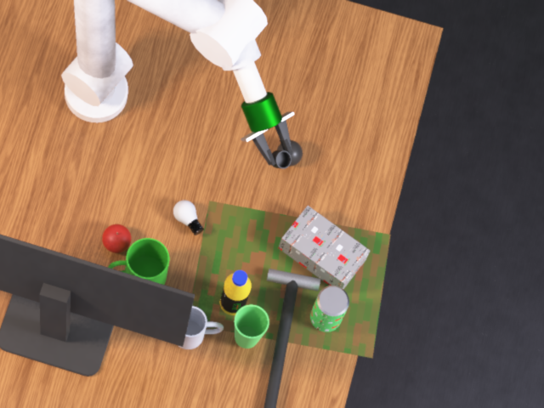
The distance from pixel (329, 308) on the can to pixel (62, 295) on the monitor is 0.6 metres.
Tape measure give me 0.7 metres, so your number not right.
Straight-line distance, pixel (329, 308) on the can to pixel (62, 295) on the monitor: 0.7 metres.
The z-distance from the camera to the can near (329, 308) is 4.9 metres.
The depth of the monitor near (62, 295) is 4.6 metres.
